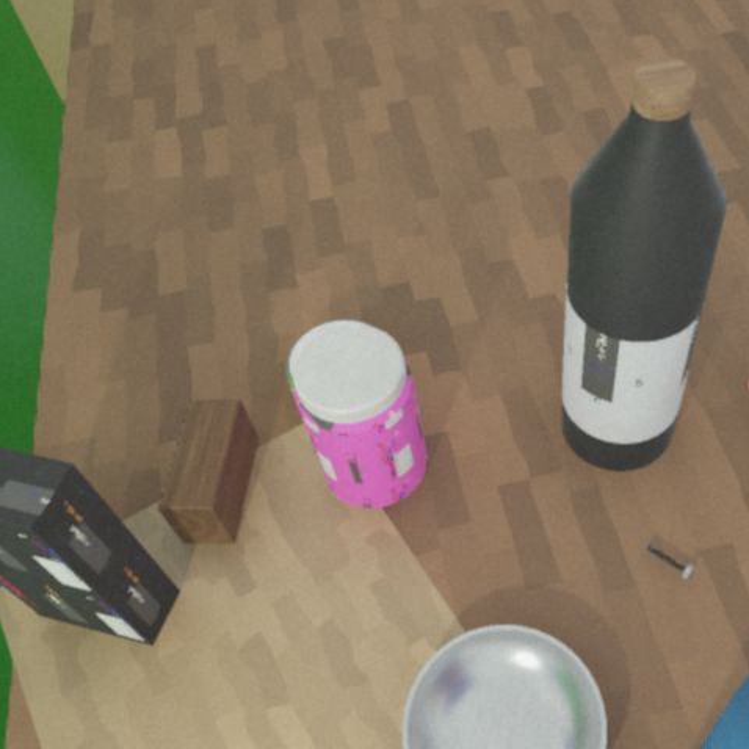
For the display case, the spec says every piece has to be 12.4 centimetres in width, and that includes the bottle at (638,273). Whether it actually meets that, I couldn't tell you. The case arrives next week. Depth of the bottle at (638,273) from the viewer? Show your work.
True size ≈ 8.4 cm
Edges: (569, 247), (709, 280)
Size in pixels = √((709 - 569)² + (280 - 247)²) = 144 px
Focal length ≈ 850 px
Depth = focal length × true size / size in pixels = 850 × 8.4 / 144 = 49.6 cm
